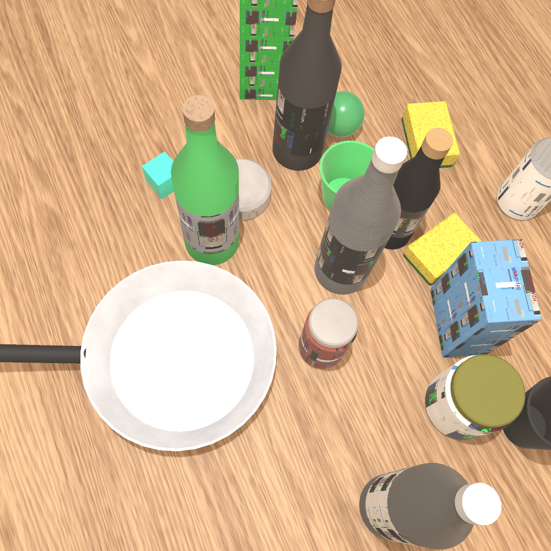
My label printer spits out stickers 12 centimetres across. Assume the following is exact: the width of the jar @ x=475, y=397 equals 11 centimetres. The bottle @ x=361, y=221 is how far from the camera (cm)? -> 81.9
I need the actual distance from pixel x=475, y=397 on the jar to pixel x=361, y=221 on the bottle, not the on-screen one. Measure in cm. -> 30.1
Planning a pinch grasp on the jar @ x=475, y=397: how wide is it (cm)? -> 11
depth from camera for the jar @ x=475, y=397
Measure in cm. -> 86.4
